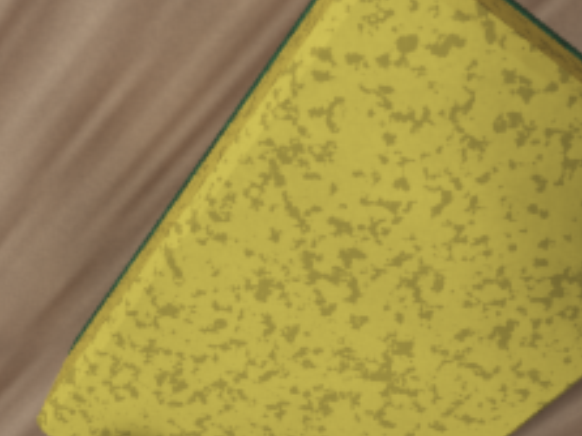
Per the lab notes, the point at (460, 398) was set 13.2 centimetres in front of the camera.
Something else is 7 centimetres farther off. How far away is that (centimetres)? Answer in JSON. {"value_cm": 20.2}
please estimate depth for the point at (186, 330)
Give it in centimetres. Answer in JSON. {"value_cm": 13}
